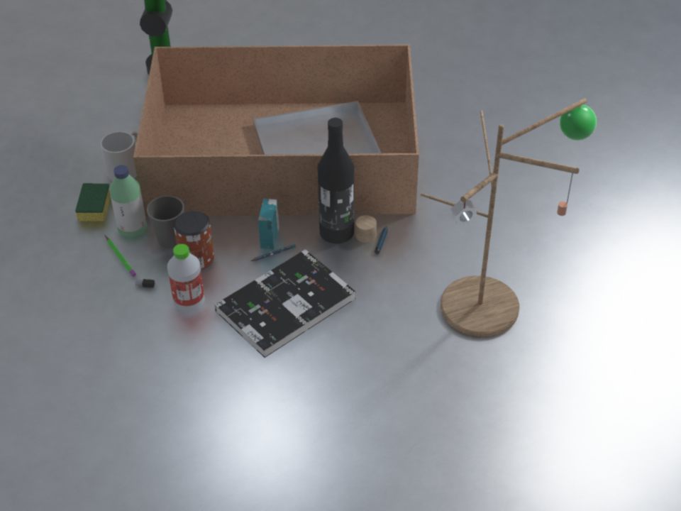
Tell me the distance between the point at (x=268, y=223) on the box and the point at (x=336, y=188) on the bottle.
0.17 meters.
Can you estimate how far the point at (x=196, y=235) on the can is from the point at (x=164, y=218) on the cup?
0.16 meters.
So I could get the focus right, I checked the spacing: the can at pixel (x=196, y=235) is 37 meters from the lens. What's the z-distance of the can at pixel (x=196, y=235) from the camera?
About 2.26 meters, going by the photo. Is 37 meters a typo?
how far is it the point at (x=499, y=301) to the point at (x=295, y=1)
1.21 meters.
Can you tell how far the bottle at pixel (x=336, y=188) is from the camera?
2.28 meters.
